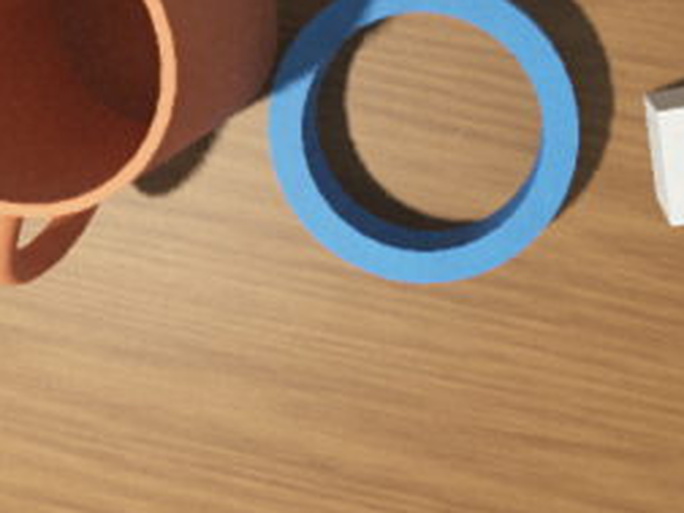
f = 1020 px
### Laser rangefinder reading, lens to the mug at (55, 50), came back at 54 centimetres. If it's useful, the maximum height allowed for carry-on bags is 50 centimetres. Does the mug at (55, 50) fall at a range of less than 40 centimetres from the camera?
No

